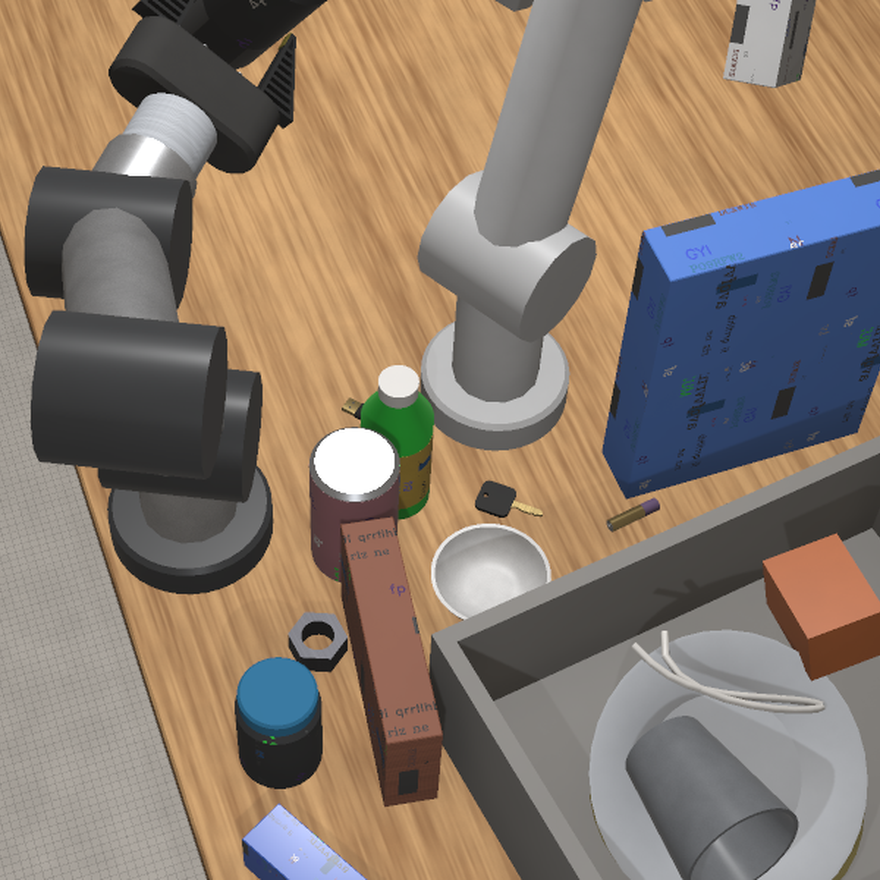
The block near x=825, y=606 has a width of 0.07 metres.
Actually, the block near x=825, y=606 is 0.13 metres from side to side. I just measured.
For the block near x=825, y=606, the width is 0.13 metres.
